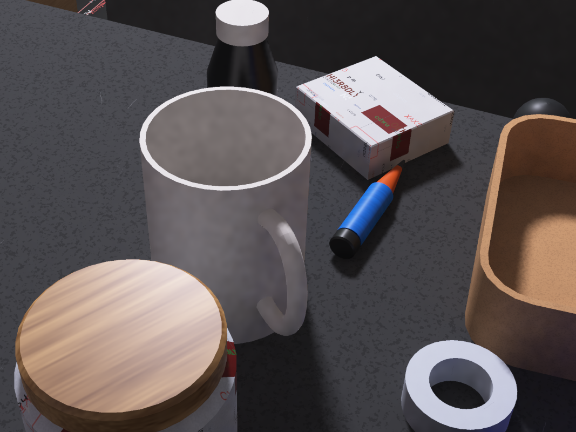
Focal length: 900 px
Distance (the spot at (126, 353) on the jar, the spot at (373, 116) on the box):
32 cm.
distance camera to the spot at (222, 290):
47 cm.
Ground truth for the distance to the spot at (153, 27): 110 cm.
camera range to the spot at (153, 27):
110 cm.
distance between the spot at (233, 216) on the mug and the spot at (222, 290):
5 cm.
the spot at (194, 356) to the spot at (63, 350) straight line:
5 cm.
